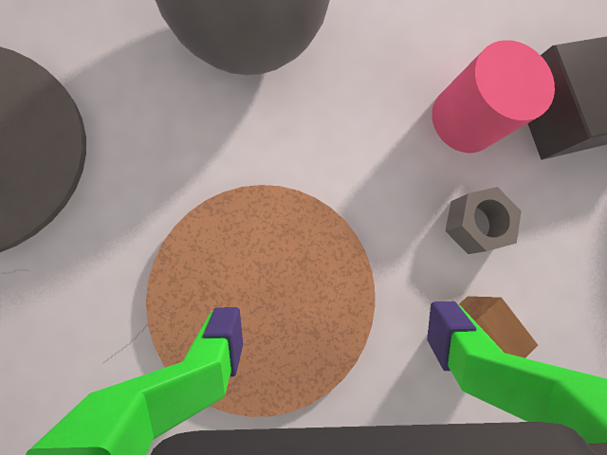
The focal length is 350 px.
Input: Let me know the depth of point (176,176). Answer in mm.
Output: 149
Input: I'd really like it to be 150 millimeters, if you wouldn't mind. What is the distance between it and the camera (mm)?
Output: 149
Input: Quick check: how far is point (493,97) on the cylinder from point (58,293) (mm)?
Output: 184
